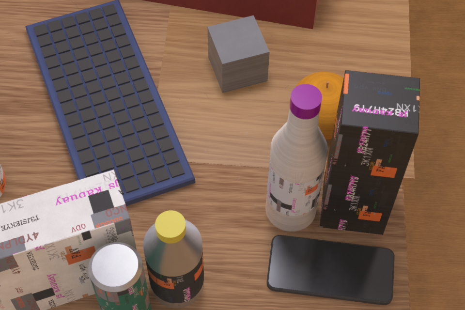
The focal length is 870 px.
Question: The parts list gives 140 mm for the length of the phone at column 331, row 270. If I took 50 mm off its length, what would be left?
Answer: 90 mm

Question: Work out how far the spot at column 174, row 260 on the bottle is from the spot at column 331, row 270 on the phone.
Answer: 203 mm

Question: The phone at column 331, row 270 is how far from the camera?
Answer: 975 mm

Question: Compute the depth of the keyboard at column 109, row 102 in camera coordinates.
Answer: 1080 mm

